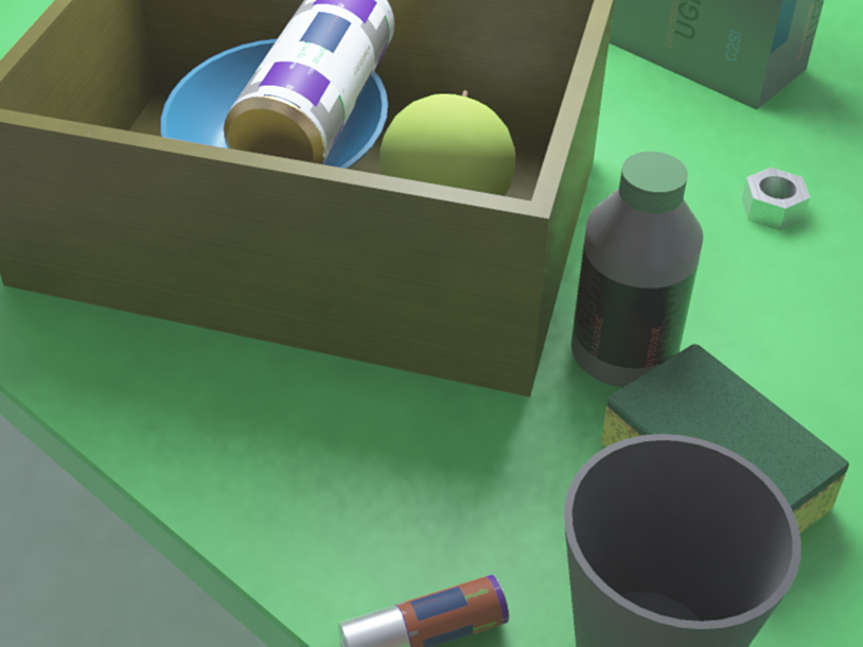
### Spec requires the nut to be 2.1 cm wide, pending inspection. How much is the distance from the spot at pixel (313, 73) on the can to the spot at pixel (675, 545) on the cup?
27.9 cm

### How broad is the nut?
3.6 cm

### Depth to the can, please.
62.6 cm

